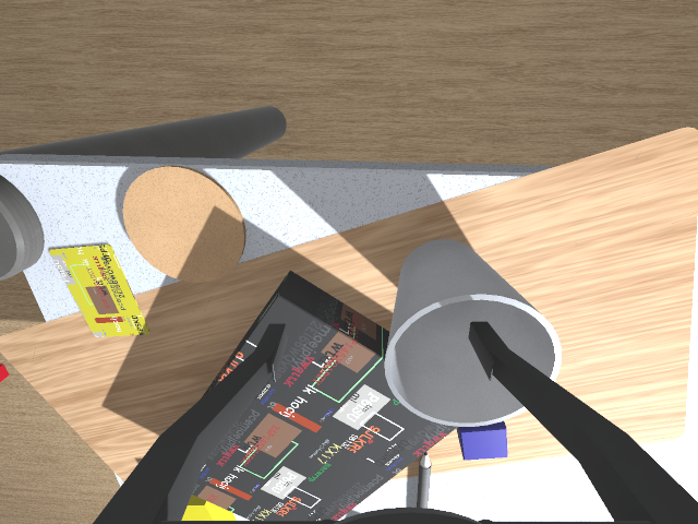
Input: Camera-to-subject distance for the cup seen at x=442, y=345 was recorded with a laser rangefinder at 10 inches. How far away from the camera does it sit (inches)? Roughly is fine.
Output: 10 inches
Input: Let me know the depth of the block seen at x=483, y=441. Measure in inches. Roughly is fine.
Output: 12 inches
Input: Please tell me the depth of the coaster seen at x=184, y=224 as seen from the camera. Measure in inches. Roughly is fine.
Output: 11 inches
